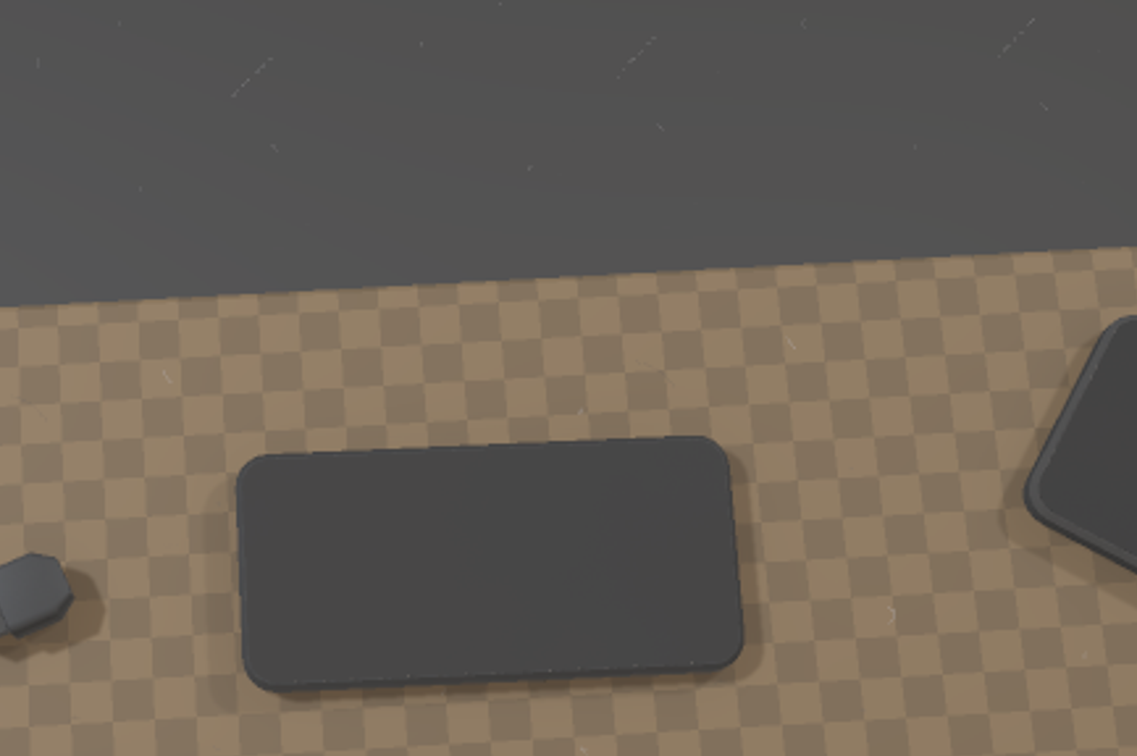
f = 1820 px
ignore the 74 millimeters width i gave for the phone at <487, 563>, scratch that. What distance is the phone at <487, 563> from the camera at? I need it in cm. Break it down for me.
Physical size: about 6.9 cm
Endpoints: (484, 444), (494, 680)
Size in the image = sqrt((494 - 484)^2 + (680 - 444)^2) = 236 px
Depth = focal length * physical size / size in the image = 1820 * 6.9 / 236 = 53.2 cm
